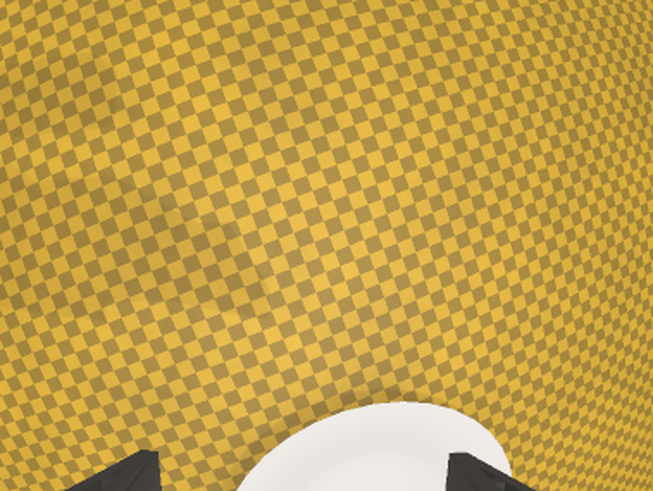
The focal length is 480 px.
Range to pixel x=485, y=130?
about 293 millimetres
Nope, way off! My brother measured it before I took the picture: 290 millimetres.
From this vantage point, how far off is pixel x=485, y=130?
290 millimetres
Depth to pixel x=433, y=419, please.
about 279 millimetres
